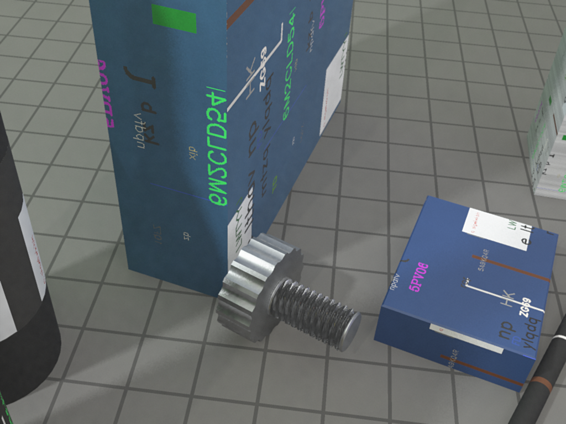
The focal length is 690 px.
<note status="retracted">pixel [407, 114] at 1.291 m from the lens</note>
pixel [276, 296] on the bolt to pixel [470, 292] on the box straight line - 0.091 m
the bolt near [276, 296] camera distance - 0.309 m
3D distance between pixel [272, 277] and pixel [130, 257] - 0.087 m
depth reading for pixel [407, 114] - 0.477 m
